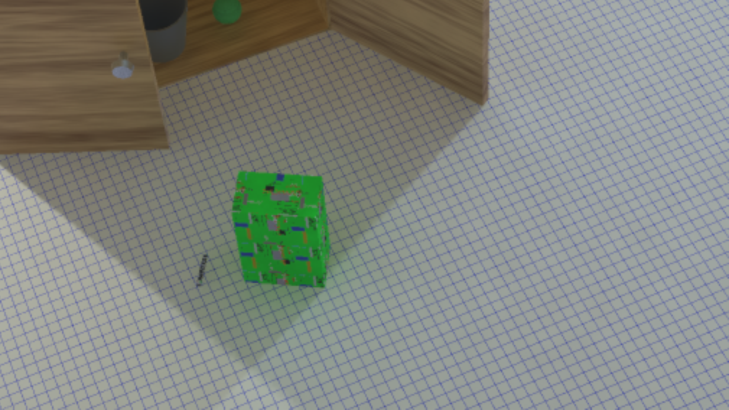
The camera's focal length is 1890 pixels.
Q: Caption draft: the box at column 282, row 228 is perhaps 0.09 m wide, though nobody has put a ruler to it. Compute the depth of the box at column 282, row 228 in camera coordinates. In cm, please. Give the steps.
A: True span ≈ 11.7 cm
Opposite edges: (235, 226), (328, 232)
Span in pixels = √((328 − 235)² + (232 − 226)²) = 93 px
Distance = focal length × true span / span in pixels = 1890 × 11.7 / 93 = 237.8 cm
